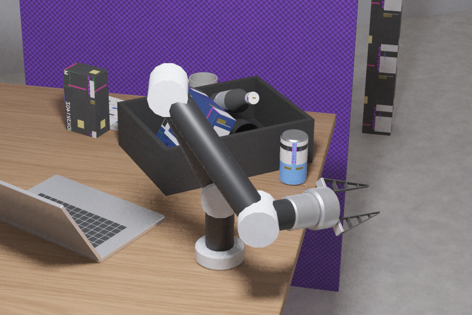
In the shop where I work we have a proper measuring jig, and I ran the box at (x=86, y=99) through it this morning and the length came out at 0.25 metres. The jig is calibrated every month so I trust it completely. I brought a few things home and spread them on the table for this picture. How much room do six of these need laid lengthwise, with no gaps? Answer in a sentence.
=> Going by the figure you gave, it's 1.5 metres.
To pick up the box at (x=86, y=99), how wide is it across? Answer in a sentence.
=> Edge to edge, the box at (x=86, y=99) spans 0.15 metres.
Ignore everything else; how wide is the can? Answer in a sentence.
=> The can measures 0.09 metres across.
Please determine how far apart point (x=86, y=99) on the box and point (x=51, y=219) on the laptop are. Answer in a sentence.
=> Taking depth into account, point (x=86, y=99) on the box and point (x=51, y=219) on the laptop are 0.85 metres apart.
